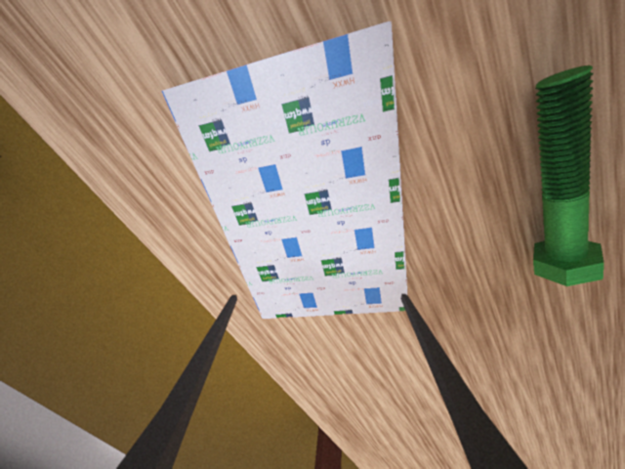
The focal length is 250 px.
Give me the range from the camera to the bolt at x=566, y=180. 0.135 meters
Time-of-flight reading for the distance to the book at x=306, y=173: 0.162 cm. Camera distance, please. Roughly 0.162 meters. The 0.162 cm figure must have the wrong number or unit.
